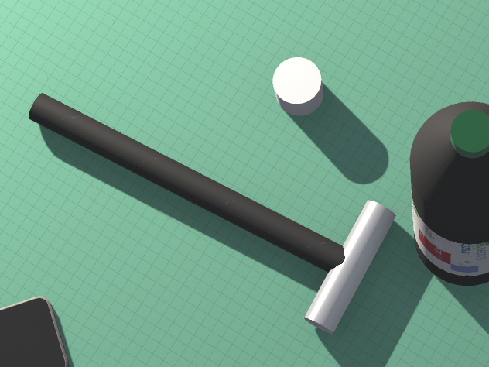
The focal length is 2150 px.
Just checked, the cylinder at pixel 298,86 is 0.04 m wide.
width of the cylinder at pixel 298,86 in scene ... 0.04 m
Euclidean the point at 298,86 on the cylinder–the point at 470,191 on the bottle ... 0.3 m
